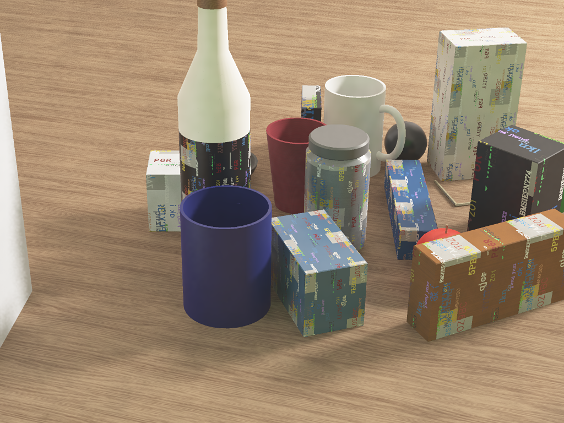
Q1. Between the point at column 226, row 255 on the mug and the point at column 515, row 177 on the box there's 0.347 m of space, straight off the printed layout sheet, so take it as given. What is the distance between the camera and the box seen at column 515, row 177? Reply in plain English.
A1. The camera is 1.091 m from the box seen at column 515, row 177.

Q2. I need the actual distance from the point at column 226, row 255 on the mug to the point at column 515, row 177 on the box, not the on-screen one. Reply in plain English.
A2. I get 0.347 m.

